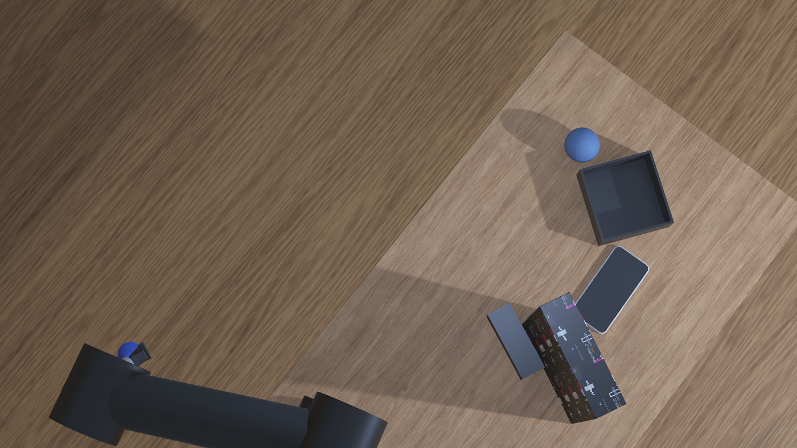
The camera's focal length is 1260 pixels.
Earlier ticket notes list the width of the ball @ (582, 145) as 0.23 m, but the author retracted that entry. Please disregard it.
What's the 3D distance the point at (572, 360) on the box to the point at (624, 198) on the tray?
Approx. 0.46 m
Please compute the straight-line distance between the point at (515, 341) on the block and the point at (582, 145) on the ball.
Approx. 0.39 m
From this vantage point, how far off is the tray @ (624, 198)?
Approx. 2.4 m
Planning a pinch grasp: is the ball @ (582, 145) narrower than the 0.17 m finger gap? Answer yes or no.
Yes
